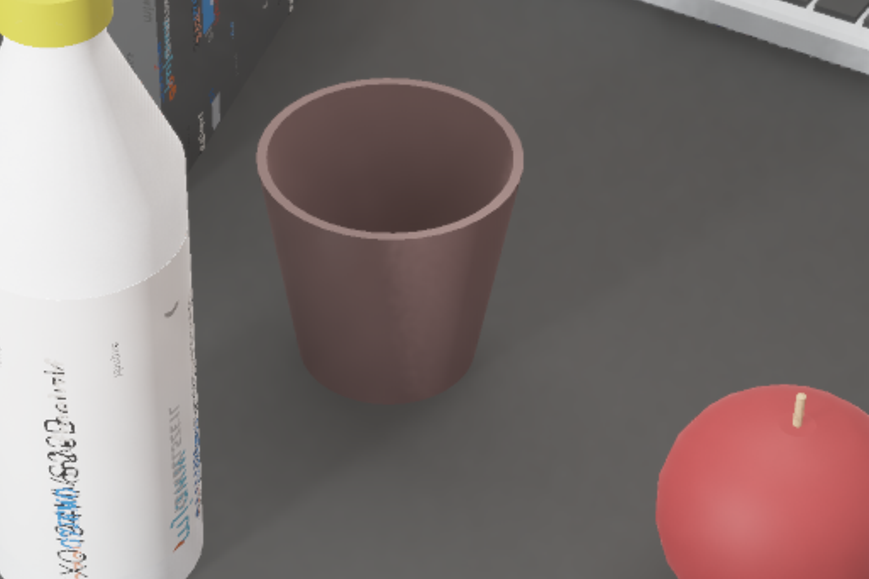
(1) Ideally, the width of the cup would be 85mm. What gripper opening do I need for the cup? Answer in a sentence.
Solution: That'd be about 72mm.
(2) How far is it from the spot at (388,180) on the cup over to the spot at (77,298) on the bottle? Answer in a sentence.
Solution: My estimate is 187mm.
